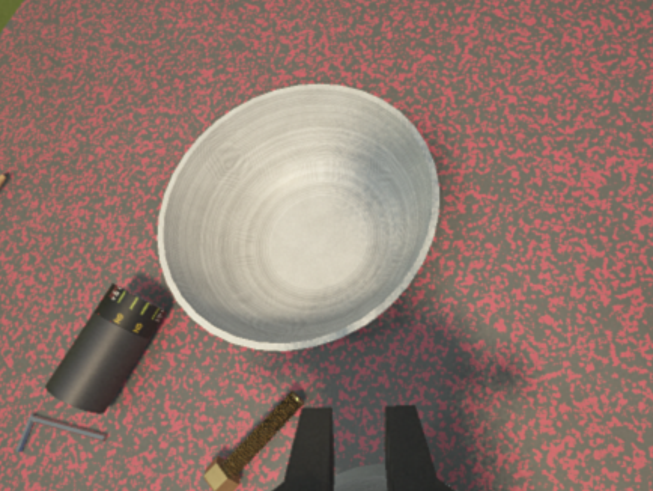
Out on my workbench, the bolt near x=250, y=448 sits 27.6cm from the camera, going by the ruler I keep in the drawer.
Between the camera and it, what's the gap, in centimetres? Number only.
27.6

